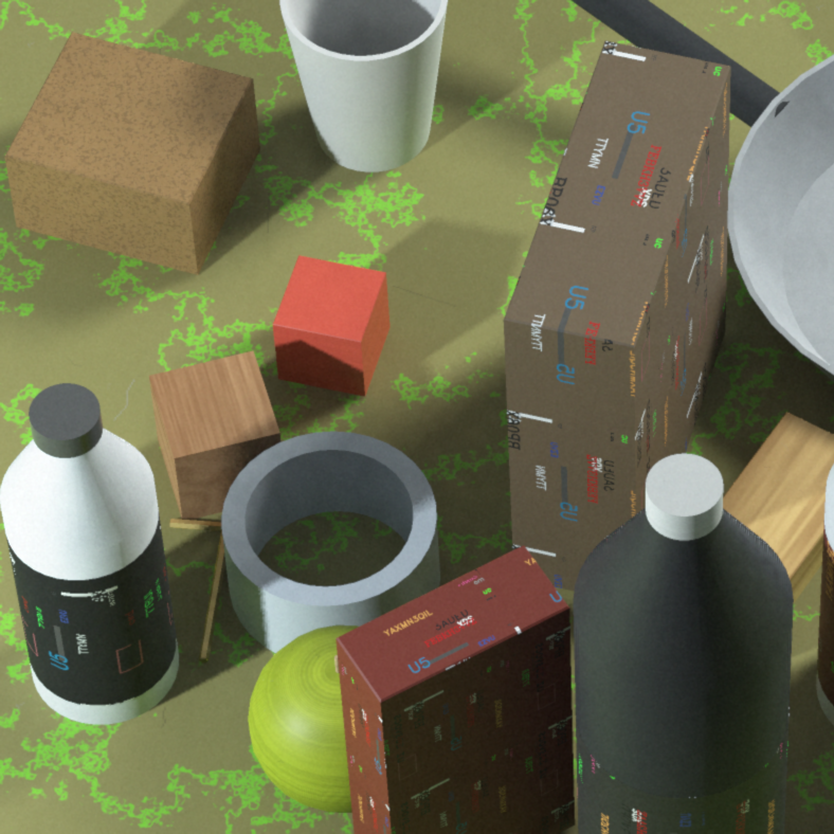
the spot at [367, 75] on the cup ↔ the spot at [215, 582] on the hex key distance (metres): 0.26
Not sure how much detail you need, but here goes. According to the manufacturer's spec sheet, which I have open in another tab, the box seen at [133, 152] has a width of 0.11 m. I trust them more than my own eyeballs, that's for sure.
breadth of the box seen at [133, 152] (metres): 0.11
